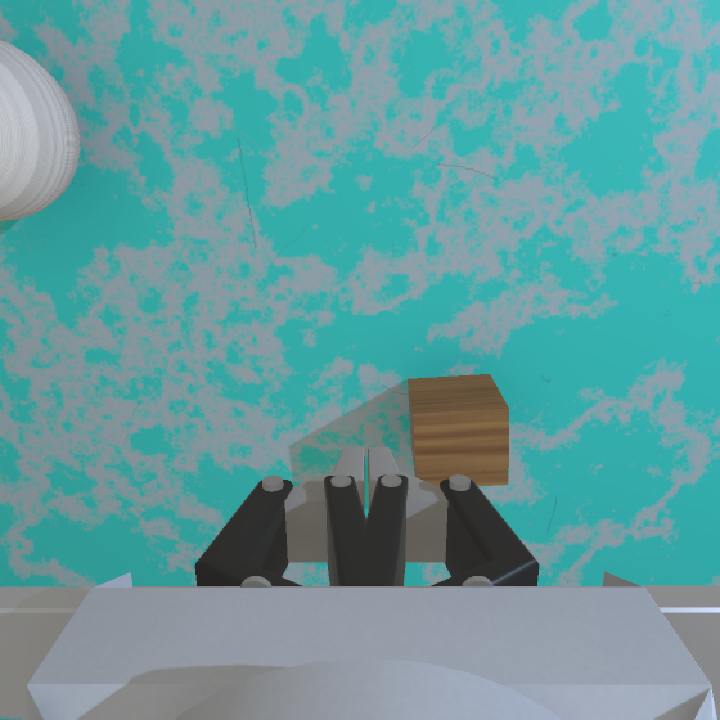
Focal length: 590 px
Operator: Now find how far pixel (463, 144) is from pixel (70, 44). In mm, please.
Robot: 169 mm
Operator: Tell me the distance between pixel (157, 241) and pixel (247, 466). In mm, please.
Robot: 120 mm
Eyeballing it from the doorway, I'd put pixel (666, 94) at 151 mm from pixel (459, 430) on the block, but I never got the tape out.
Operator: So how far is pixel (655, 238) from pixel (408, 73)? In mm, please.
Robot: 131 mm
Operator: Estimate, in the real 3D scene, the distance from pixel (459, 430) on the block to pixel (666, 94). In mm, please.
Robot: 164 mm
